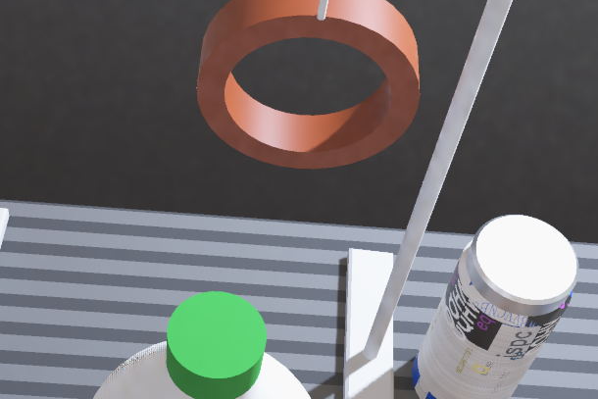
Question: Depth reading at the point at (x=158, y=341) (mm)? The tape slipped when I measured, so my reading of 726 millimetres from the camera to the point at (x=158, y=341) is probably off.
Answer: 660 millimetres

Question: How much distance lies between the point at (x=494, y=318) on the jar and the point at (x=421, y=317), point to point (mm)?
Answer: 146 millimetres

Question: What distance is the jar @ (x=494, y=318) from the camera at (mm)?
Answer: 553 millimetres

